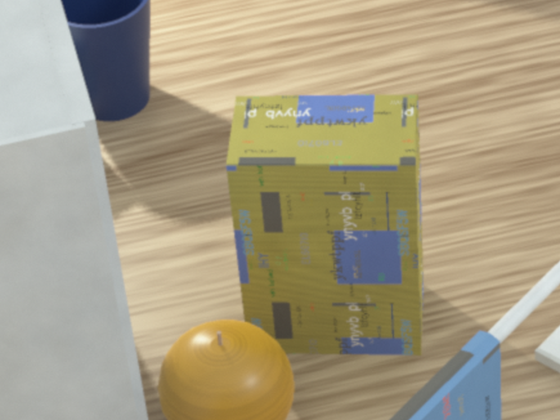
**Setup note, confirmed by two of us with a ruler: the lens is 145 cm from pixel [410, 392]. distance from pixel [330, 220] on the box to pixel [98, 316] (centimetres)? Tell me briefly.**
23.3 cm

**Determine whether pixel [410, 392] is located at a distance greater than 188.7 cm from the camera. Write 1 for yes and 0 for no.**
0

